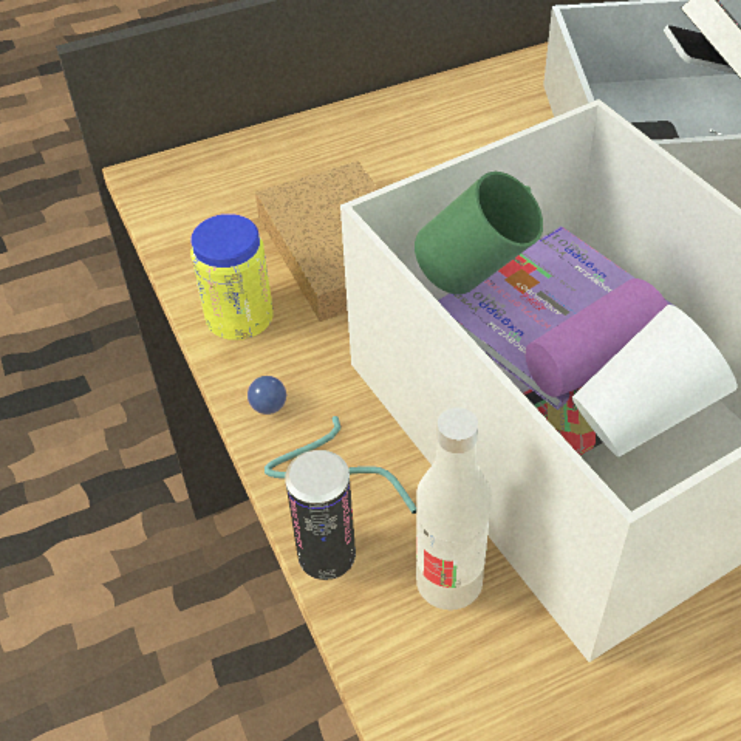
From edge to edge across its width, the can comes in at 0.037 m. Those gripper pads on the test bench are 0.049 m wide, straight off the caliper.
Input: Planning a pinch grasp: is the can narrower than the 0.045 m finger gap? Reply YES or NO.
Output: YES
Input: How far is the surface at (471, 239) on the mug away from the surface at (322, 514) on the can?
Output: around 0.193 m
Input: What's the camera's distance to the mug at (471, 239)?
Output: around 0.647 m
